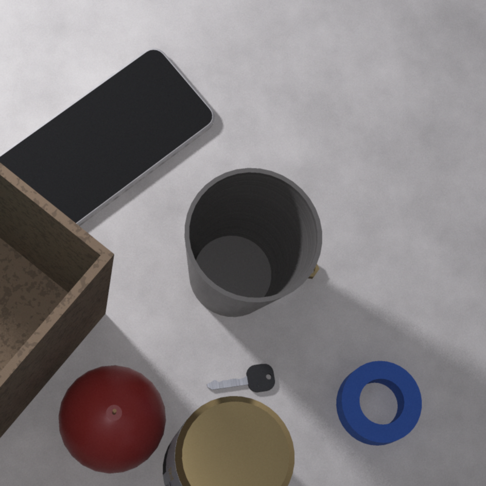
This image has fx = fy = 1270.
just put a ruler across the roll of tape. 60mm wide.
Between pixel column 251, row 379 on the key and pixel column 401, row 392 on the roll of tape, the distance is 106mm.
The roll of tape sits 894mm from the camera.
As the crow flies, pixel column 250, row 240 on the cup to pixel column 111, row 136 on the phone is 126mm.
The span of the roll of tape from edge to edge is 60mm.
